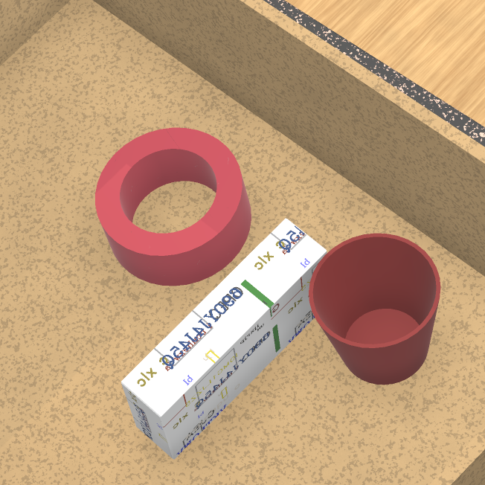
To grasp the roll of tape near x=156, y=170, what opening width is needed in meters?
0.11 meters
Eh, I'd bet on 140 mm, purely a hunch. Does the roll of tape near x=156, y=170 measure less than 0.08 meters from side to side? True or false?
false
